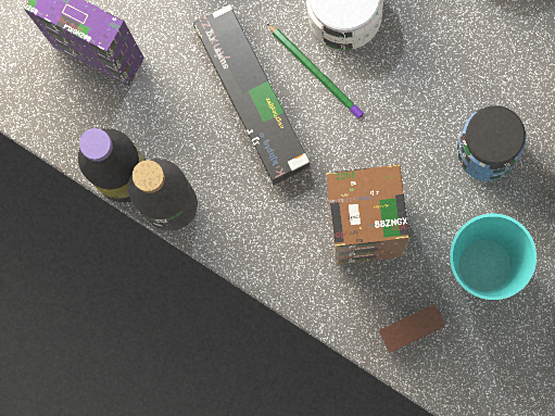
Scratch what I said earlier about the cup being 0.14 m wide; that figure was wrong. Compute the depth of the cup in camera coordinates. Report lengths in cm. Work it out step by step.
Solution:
Real span ≈ 9.0 cm
Endpoints: (450, 256), (535, 256)
Span in the image = 535 - 450 = 85 px
Focal length ≈ 1810 px
Depth = focal length · real span / span in the image = 1810 · 9.0 / 85 = 191.6 cm
